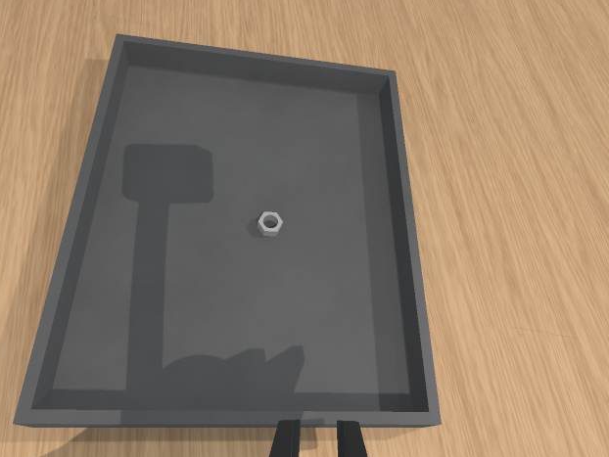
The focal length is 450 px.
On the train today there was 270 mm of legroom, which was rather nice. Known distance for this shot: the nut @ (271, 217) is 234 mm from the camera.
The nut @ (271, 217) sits 234 mm from the camera.
